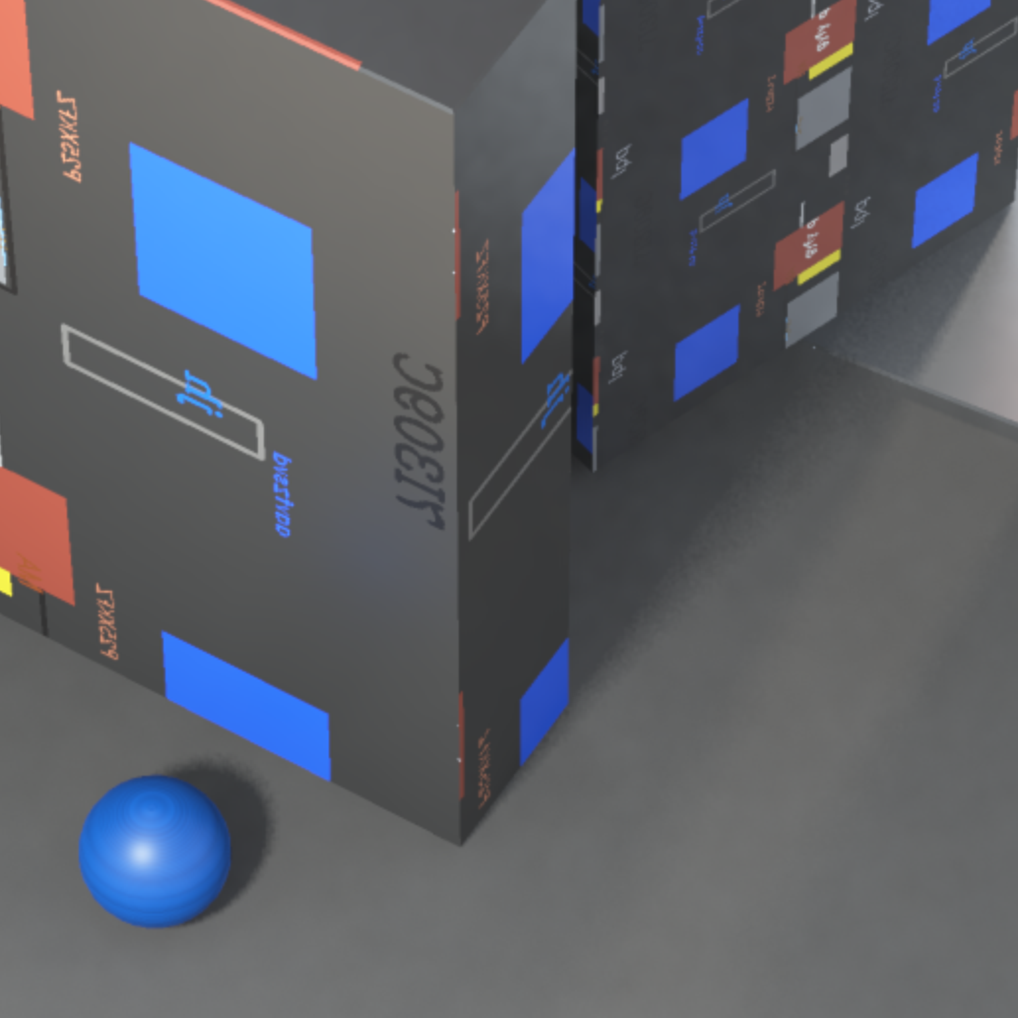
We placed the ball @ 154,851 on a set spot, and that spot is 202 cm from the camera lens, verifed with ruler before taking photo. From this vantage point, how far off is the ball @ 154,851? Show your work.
Distance: about 202.0 cm (your figure)
No estimate is needed, so the answer is 202.0 cm.
